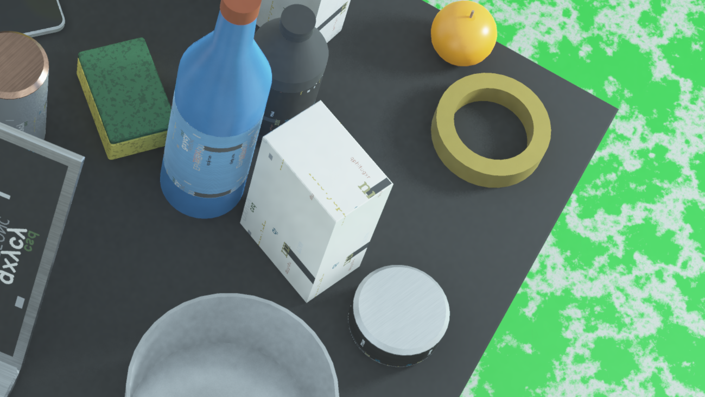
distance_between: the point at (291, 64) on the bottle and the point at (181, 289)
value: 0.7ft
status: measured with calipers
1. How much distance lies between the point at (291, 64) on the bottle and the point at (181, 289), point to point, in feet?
0.7ft
